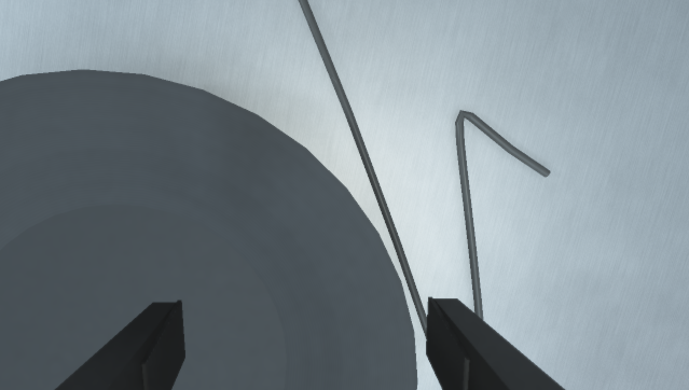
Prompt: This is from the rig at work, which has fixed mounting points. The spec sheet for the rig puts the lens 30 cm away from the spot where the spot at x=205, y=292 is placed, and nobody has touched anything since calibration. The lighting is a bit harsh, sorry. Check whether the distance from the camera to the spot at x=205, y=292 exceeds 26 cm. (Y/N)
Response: Y.

